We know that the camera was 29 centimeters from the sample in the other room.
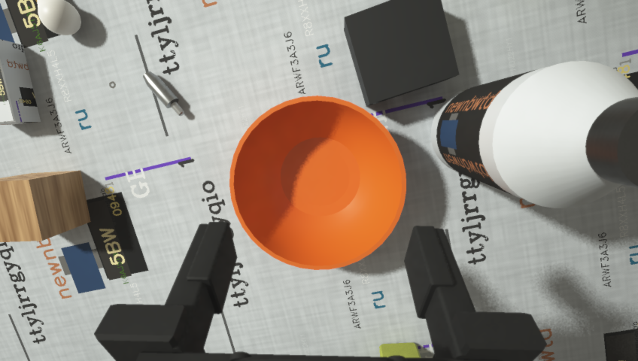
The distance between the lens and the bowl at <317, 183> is 25 centimeters.
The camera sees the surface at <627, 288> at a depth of 25.2 centimeters.
